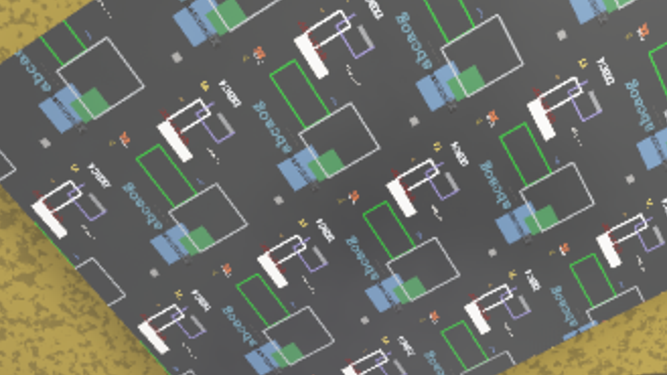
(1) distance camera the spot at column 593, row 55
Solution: About 15 centimetres
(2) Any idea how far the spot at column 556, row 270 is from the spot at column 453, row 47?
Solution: About 8 centimetres
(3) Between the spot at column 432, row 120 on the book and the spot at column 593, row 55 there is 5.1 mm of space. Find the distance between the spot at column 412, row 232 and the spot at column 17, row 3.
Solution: About 14.6 centimetres
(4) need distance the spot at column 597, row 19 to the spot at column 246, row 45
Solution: About 10.2 centimetres
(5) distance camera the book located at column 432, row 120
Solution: About 16.5 centimetres
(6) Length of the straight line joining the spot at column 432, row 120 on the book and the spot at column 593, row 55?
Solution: I think there's been a mix-up: it looks like 5.1 centimetres, not 5.1 mm.
